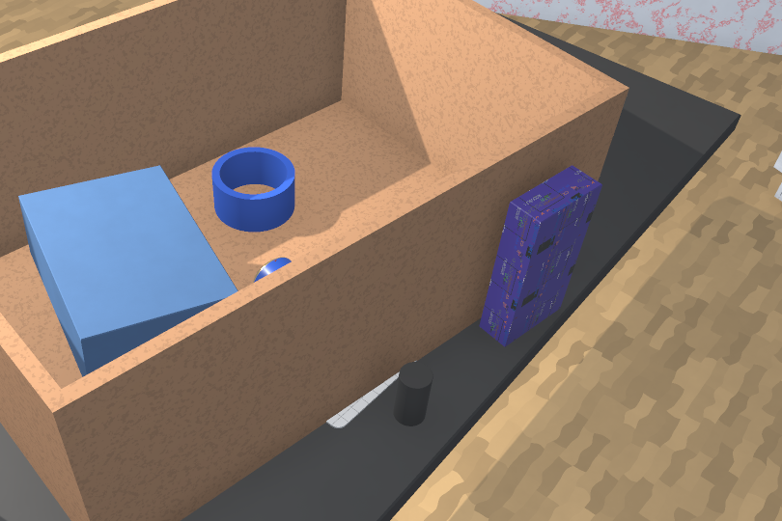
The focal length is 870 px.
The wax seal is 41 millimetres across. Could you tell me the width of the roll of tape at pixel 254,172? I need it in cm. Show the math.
Distance from the camera ≈ 96.7 cm
Endpoints: (213, 189), (294, 189)
Size in pixels = 294 - 213 = 81 px
True size = distance from the camera * size in pixels / focal length = 96.7 * 81 / 870 = 9.0 cm
